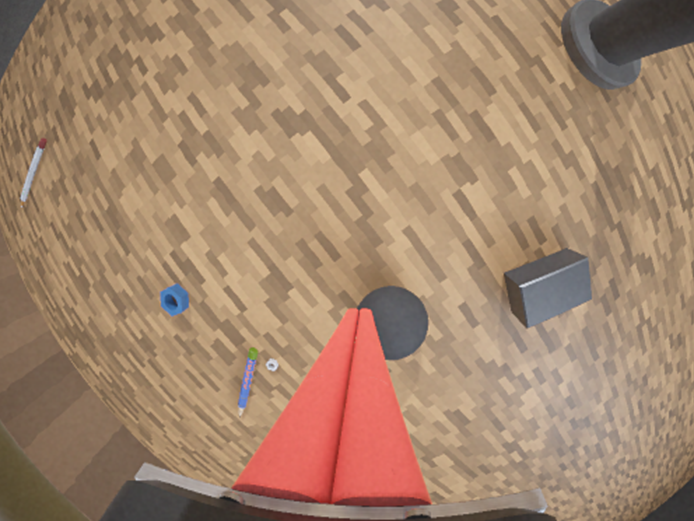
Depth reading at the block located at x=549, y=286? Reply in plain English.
The distance from the camera to the block located at x=549, y=286 is 21 cm.
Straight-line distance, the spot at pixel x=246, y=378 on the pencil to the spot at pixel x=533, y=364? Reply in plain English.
Straight-line distance, the spot at pixel x=246, y=378 on the pencil to the spot at pixel x=533, y=364: 28.4 cm.
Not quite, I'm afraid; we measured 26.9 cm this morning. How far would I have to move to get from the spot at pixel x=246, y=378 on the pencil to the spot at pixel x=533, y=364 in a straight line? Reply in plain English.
Measured point to point, the spot at pixel x=246, y=378 on the pencil and the spot at pixel x=533, y=364 are 26.9 cm apart.
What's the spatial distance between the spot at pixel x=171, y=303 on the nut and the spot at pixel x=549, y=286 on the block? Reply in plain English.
Measured in 3D, the distance from the spot at pixel x=171, y=303 on the nut to the spot at pixel x=549, y=286 on the block is 31.8 cm.
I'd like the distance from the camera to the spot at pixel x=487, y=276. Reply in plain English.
The z-distance from the camera to the spot at pixel x=487, y=276 is 23.7 cm.
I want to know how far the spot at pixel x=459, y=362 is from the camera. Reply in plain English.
The camera sees the spot at pixel x=459, y=362 at a depth of 25.9 cm.
